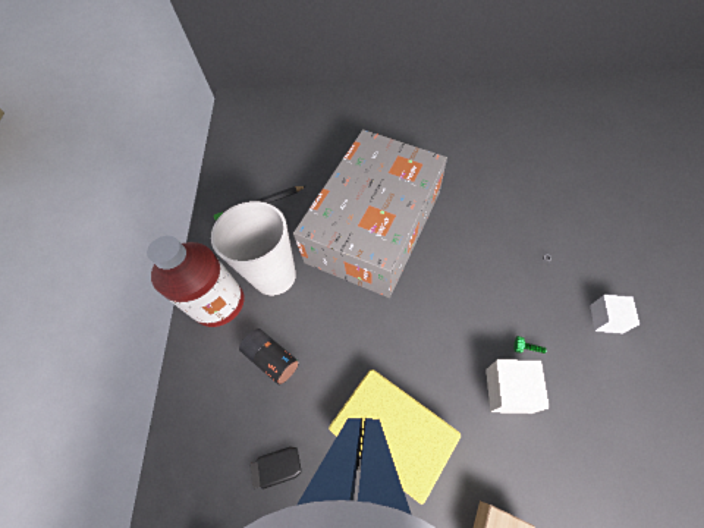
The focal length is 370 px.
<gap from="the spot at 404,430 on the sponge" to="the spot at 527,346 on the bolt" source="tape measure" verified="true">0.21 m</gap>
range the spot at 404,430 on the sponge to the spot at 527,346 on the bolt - 0.21 m
